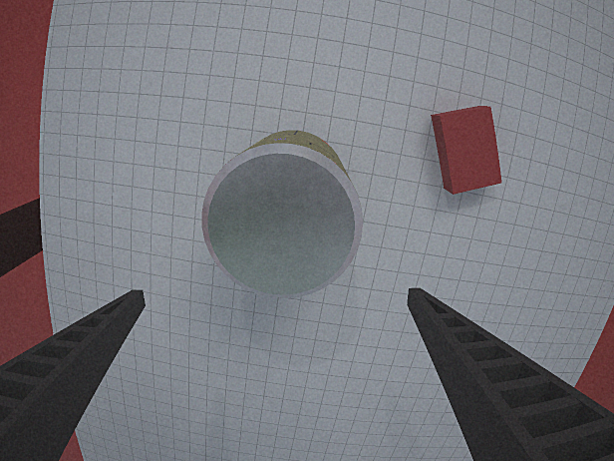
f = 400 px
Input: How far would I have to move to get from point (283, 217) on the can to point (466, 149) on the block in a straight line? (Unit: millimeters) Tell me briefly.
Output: roughly 149 mm
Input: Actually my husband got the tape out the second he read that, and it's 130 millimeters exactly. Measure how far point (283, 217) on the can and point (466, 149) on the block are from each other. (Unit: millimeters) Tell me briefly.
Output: You said it's 130 mm.
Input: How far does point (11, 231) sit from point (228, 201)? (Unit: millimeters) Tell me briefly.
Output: Straight line: 454 mm.
